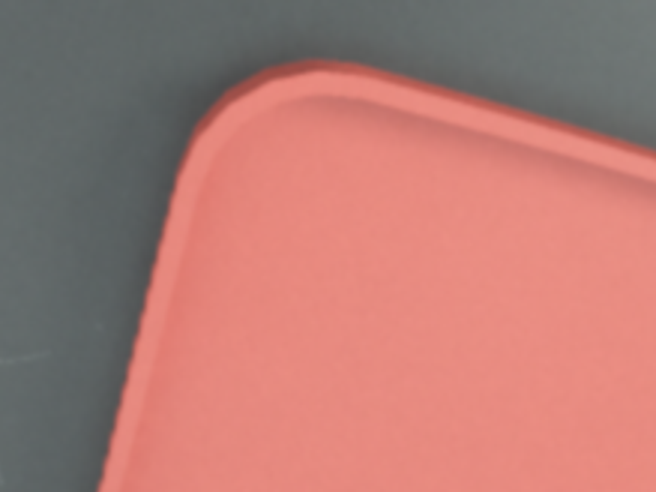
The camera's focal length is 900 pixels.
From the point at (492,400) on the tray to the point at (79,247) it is 0.129 metres.
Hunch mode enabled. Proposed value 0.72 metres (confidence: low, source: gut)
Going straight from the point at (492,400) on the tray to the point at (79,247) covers 0.129 metres.
